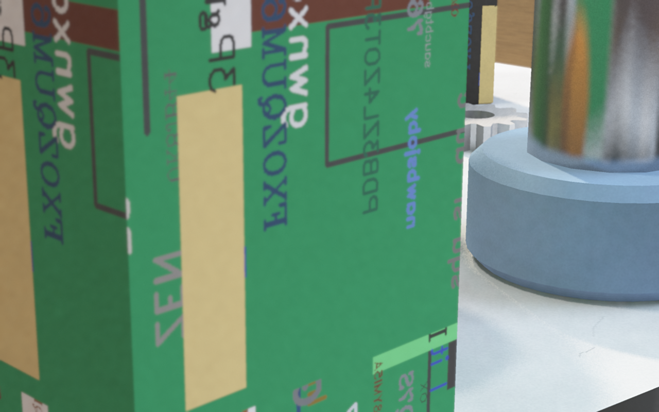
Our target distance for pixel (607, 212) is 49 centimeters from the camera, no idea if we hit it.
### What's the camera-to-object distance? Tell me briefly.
The distance from the camera to pixel (607, 212) is 36.7 centimeters.

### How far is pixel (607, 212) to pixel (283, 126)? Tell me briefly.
The straight-line distance between pixel (607, 212) and pixel (283, 126) is 22.1 centimeters.

